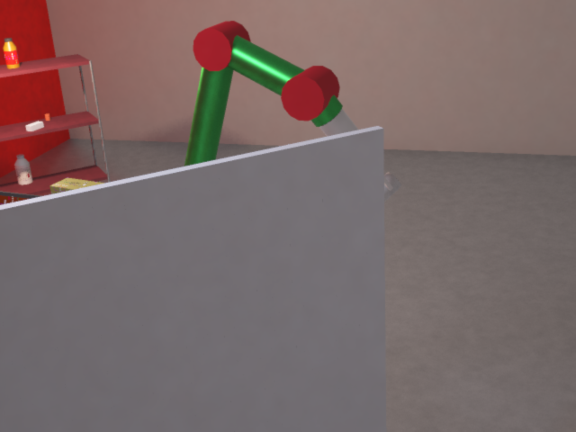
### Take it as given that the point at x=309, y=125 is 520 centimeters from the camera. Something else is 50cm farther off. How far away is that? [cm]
570cm

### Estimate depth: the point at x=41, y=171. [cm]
around 510cm

